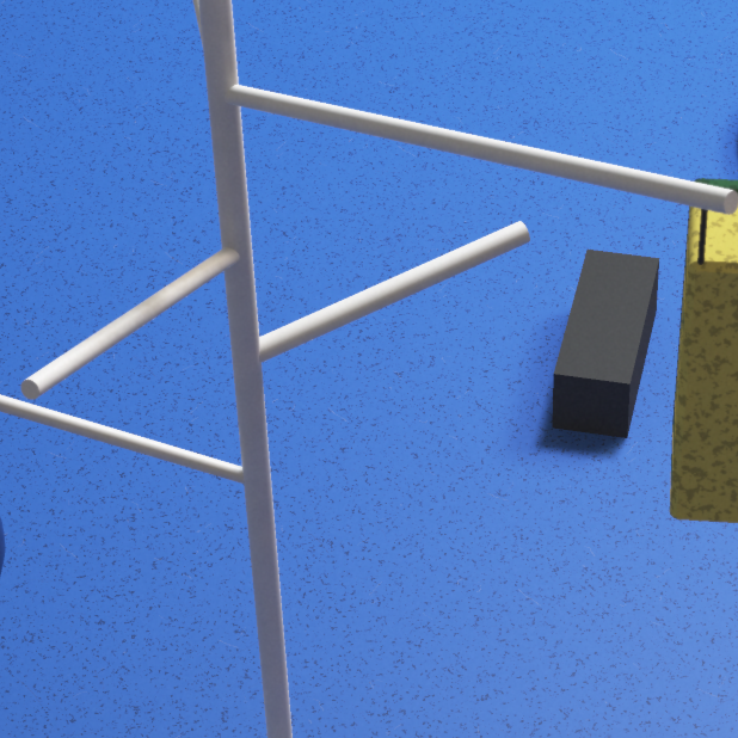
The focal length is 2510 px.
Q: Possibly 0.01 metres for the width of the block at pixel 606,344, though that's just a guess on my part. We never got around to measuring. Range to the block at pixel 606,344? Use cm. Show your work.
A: True size ≈ 4.1 cm
Endpoints: (565, 334), (646, 352)
Size in the image = √((646 - 565)² + (352 - 334)²) = 83 px
Depth = focal length · true size / size in the image = 2510 · 4.1 / 83 = 124.0 cm
